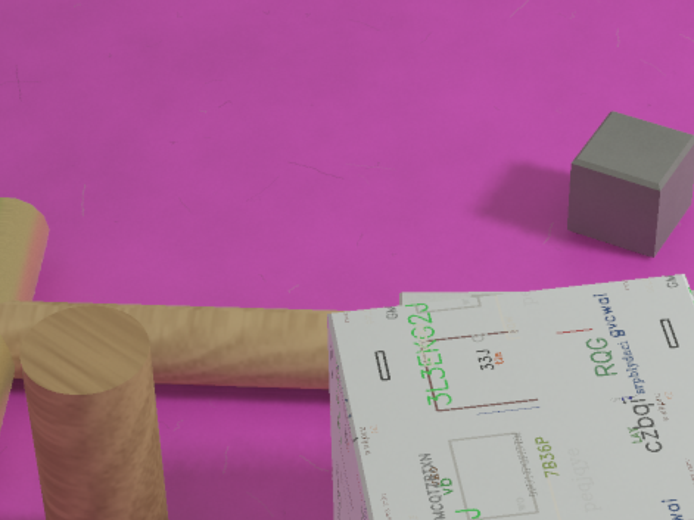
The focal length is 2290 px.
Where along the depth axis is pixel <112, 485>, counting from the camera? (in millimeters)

626

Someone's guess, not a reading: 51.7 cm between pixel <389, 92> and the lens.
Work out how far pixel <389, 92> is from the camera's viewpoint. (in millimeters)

844

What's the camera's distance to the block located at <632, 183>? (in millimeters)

755

